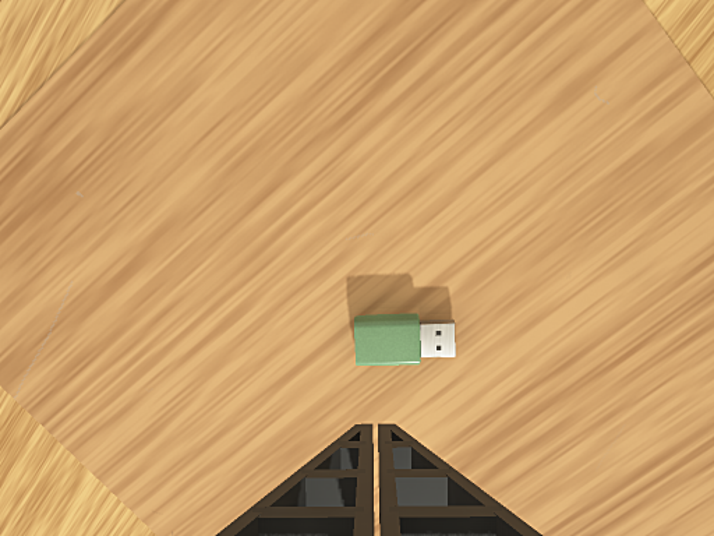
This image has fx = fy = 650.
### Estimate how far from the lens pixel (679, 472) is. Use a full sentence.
The depth of pixel (679, 472) is 23.6 centimetres.

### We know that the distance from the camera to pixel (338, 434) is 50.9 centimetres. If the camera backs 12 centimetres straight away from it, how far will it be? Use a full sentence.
It works out to 62.9 centimetres.

